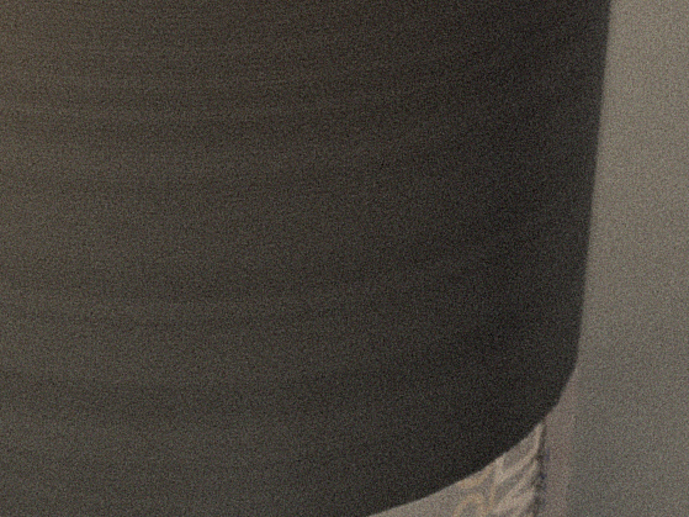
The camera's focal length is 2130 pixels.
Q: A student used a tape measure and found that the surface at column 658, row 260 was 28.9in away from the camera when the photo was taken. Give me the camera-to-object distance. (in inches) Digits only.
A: 28.9
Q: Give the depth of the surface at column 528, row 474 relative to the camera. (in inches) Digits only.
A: 11.5
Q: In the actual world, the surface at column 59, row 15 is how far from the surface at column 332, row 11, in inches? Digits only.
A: 1.2
